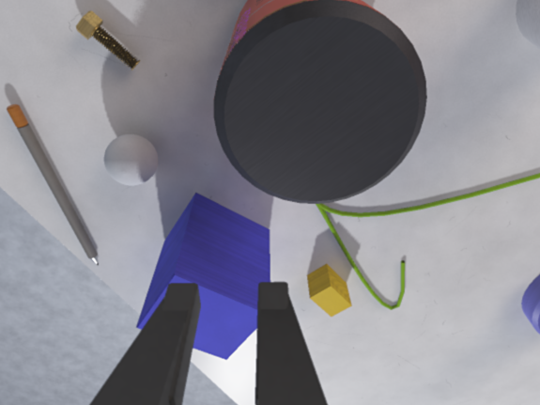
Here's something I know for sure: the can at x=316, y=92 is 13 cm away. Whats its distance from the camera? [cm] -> 13 centimeters.
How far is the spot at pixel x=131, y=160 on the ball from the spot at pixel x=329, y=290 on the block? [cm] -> 17.2 centimeters.
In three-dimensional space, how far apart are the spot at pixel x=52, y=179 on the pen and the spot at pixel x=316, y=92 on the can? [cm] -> 21.3 centimeters.
